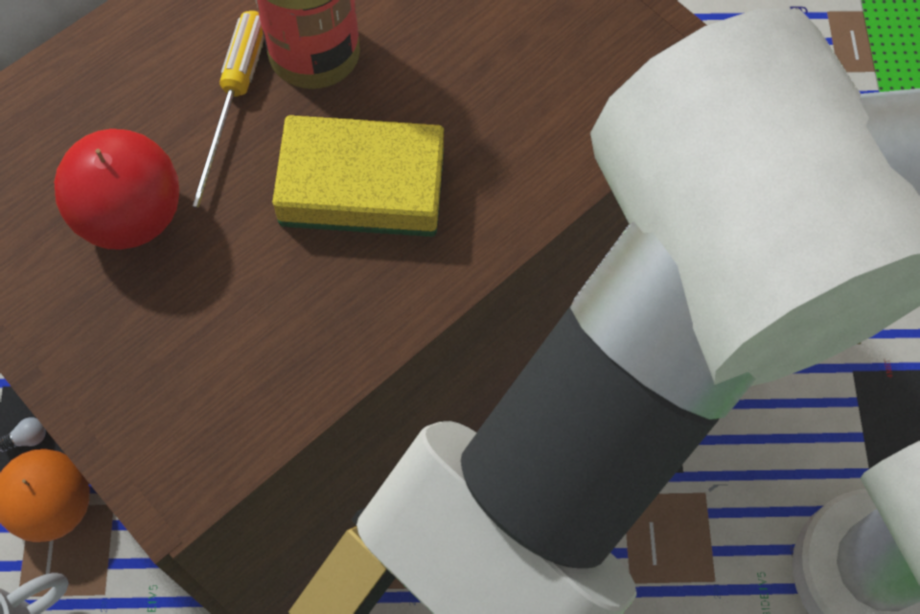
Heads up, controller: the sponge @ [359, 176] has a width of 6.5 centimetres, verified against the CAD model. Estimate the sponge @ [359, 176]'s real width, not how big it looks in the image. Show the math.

Actual size ≈ 6.5 cm (your figure)
There's nothing to calculate: the width is 6.5 cm.
